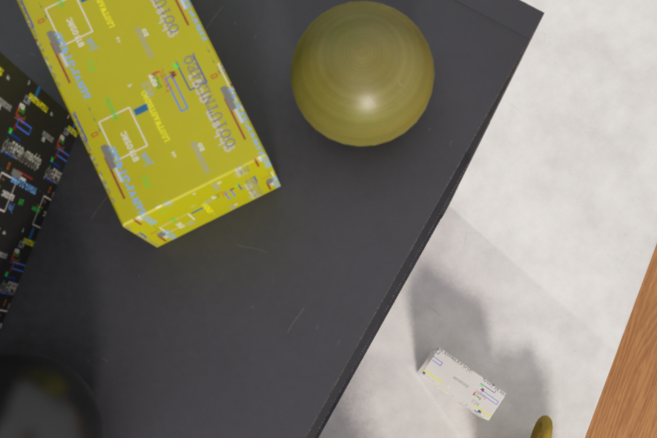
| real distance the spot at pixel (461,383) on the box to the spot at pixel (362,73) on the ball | 59 centimeters. |
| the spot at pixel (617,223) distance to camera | 107.9 centimeters. |
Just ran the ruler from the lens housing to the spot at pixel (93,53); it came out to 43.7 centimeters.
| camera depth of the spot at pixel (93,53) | 43.7 centimeters. |
